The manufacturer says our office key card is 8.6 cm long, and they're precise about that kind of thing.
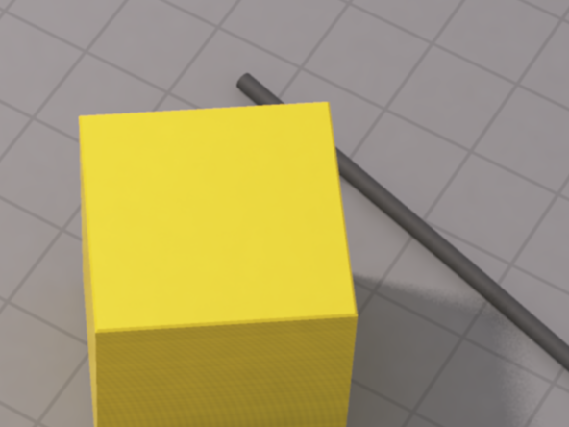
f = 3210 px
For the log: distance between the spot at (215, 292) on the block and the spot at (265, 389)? The straight-line distance between the spot at (215, 292) on the block and the spot at (265, 389) is 3.1 cm.
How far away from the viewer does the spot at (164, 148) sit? Along the camera's viewing axis, the spot at (164, 148) is 70.6 cm out.
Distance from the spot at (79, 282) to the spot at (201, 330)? The vector from the spot at (201, 330) to the spot at (79, 282) has a length of 8.8 cm.
